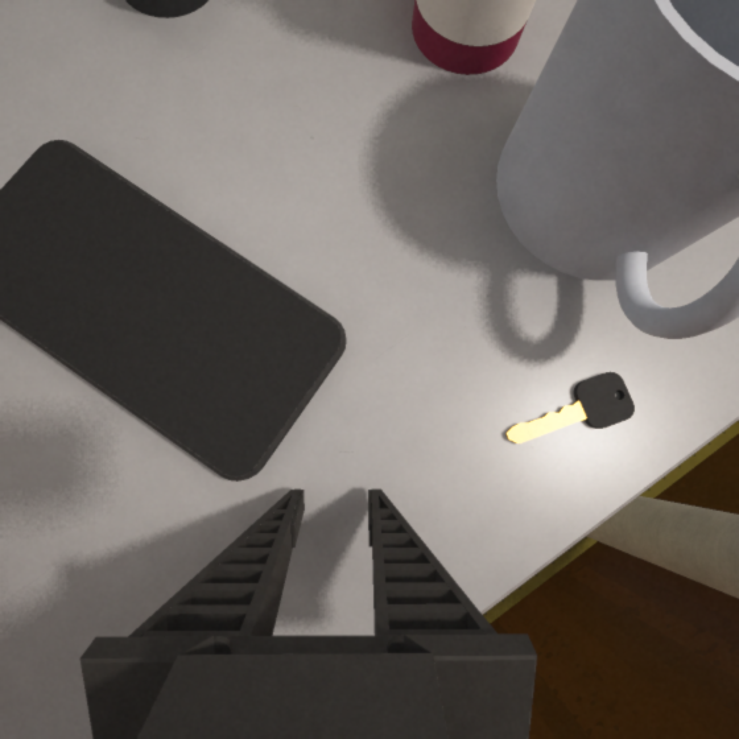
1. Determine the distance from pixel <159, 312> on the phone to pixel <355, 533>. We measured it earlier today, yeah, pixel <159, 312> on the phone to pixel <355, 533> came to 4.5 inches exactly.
4.5 inches
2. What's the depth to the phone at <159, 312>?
6.7 inches
